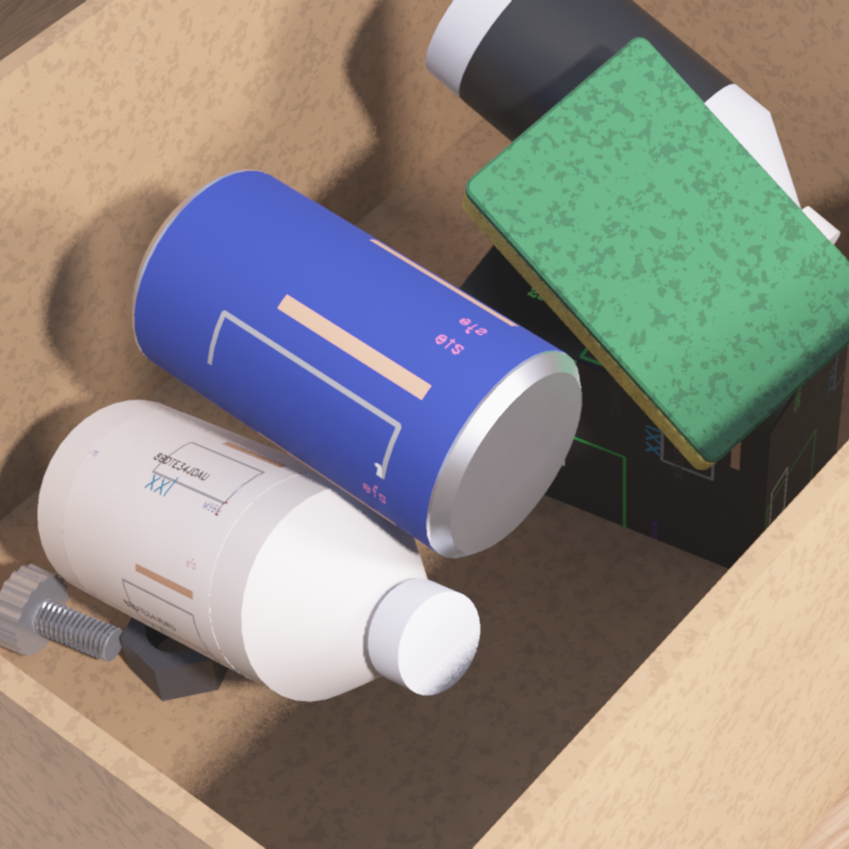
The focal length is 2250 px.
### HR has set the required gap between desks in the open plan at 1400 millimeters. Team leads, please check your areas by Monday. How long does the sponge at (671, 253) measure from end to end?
112 millimeters, roughly.

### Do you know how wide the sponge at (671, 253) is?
I'd estimate 76 millimeters.

